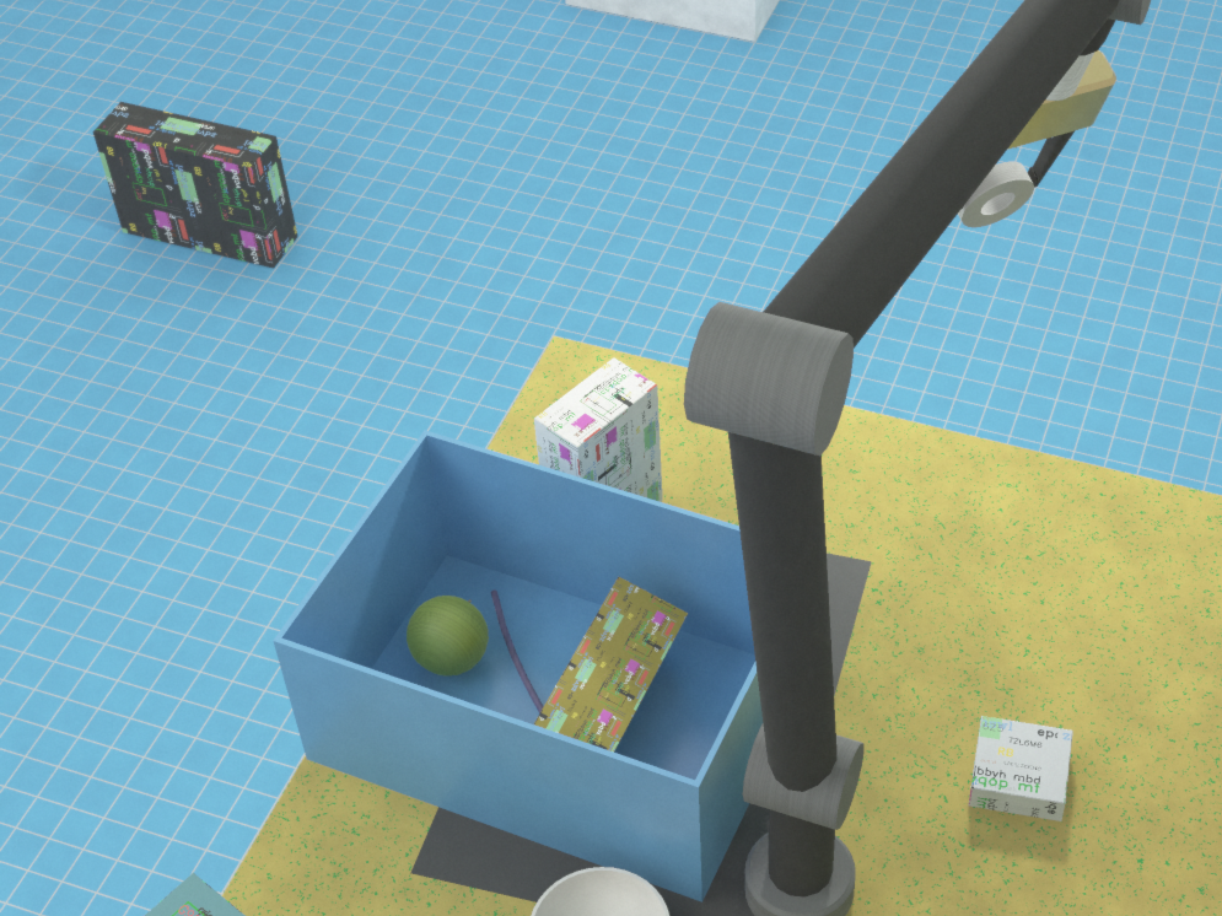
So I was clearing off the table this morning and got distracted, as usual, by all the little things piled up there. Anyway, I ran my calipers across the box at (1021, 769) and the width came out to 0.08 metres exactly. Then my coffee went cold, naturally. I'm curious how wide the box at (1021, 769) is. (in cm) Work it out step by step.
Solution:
Actual span ≈ 8.0 cm, as given
Answer: 8.0 cm
